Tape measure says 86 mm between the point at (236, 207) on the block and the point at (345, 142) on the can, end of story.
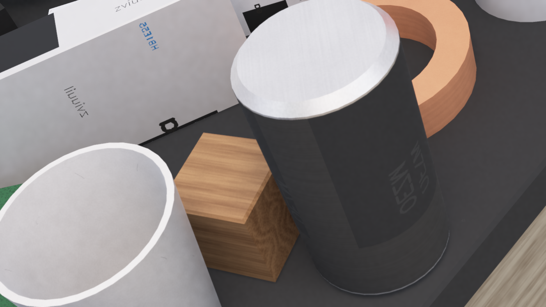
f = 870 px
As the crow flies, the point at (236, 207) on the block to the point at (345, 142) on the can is 86 mm.
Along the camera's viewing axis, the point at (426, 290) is 385 mm out.
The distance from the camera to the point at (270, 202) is 398 mm.
